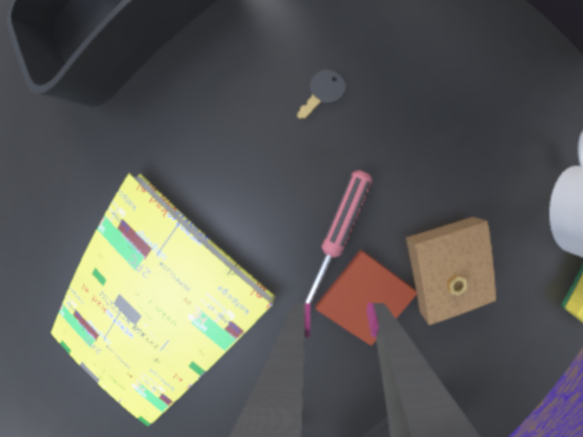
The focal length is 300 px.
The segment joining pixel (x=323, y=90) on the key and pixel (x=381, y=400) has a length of 27 centimeters.
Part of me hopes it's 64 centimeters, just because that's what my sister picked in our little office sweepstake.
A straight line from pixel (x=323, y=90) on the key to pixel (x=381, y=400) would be 27 centimeters long.
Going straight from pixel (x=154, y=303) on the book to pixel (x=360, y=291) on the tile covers 16.6 centimeters.
